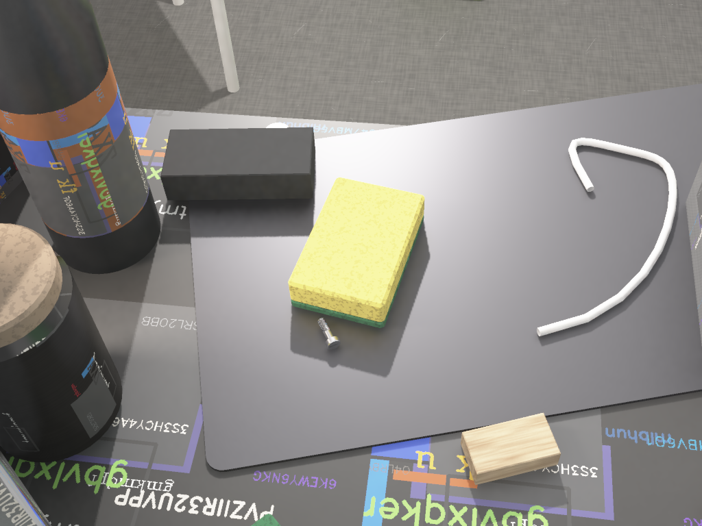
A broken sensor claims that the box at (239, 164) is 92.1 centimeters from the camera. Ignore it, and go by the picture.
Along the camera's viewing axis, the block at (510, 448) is 51.2 centimeters out.
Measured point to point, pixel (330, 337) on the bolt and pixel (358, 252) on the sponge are 6.2 centimeters apart.
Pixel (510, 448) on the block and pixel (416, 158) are 25.3 centimeters apart.
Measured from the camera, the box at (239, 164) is 64.4 centimeters away.
